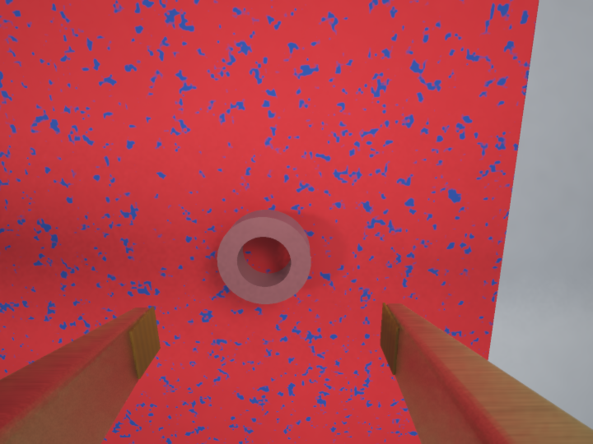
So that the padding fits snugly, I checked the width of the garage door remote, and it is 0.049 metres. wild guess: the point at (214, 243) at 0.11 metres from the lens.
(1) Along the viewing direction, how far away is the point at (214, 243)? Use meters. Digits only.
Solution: 0.191
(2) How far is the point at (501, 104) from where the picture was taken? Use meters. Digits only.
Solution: 0.167
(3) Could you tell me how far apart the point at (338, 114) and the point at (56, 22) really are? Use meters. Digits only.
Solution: 0.161
